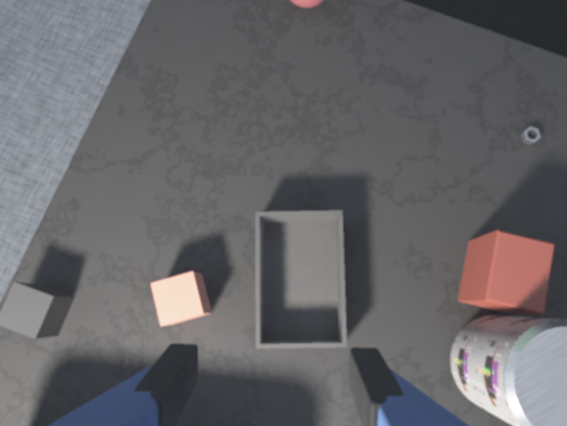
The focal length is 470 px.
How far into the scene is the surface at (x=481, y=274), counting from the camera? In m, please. 0.342 metres
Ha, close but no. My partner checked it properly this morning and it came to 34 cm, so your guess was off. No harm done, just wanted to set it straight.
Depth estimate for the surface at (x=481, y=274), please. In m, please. 0.34 metres
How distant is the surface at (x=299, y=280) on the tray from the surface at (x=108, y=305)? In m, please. 0.16 metres
